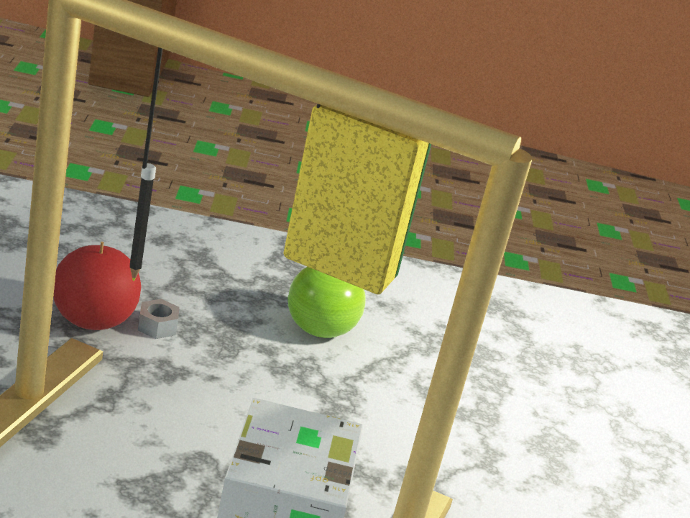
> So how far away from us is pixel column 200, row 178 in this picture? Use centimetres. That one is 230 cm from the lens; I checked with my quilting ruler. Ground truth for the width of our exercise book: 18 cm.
230 cm
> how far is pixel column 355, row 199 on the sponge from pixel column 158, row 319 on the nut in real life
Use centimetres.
25.6 cm
